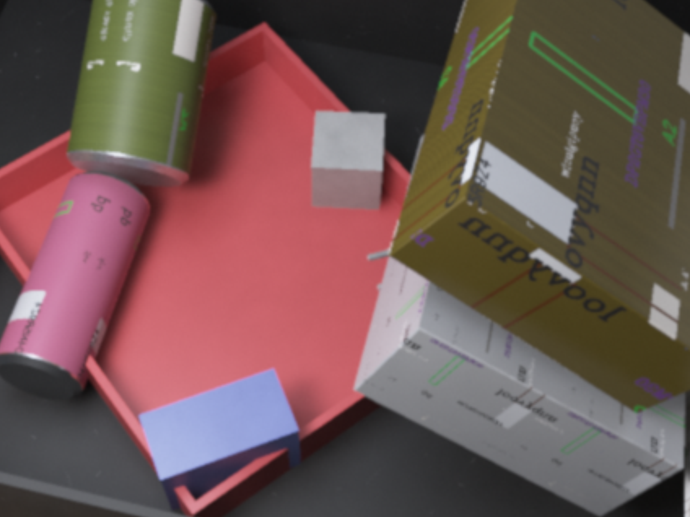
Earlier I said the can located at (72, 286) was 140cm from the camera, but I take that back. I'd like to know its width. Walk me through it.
Distance from the camera ≈ 65.7 cm
Endpoints: (33, 268), (114, 302)
Apparent span = √((114 − 33)² + (302 − 268)²) = 88 px
Focal length ≈ 1130 px
Real span = distance from the camera × apparent span ÷ focal length = 65.7 × 88 ÷ 1130 = 5.1 cm
